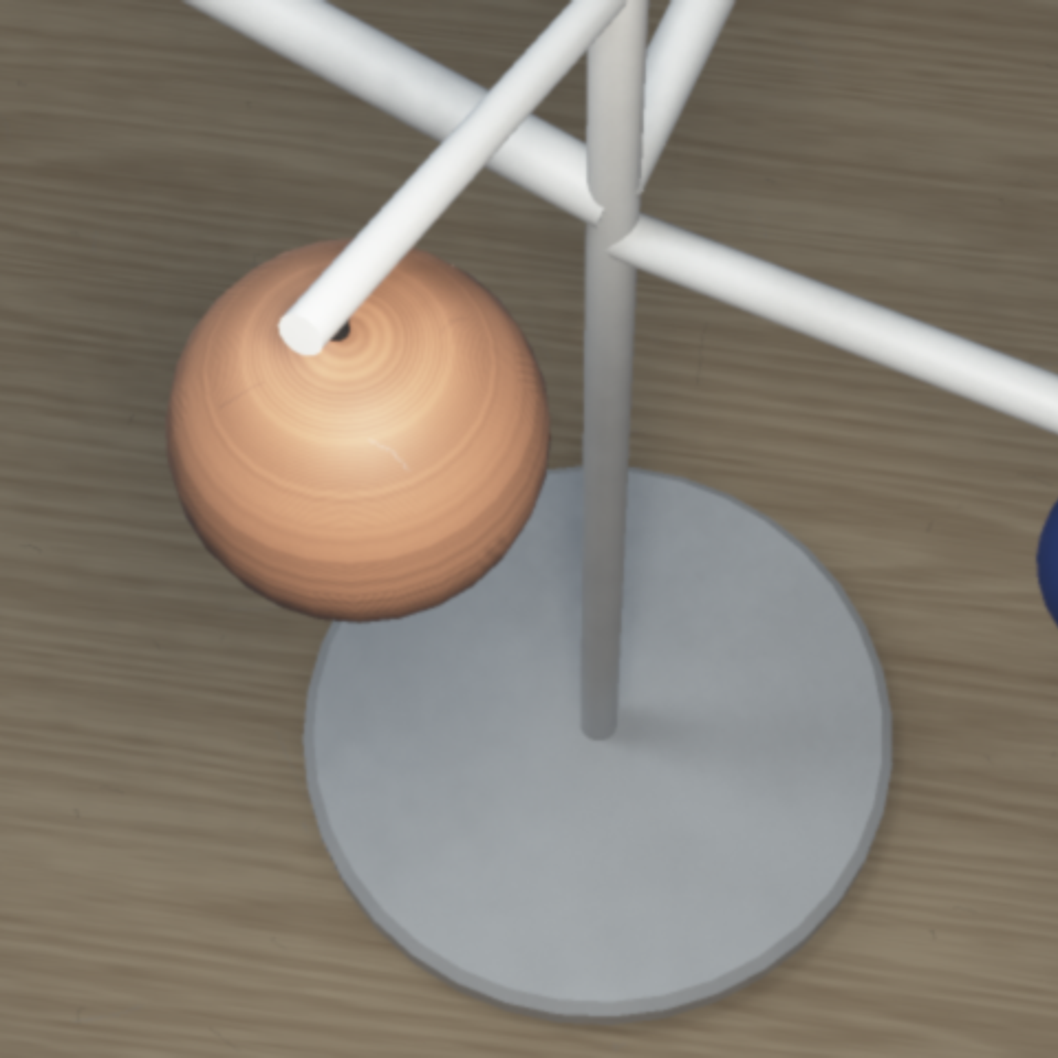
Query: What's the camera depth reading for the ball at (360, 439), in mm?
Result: ~371 mm
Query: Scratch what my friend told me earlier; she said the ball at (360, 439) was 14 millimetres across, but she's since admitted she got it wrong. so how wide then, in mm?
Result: ~55 mm
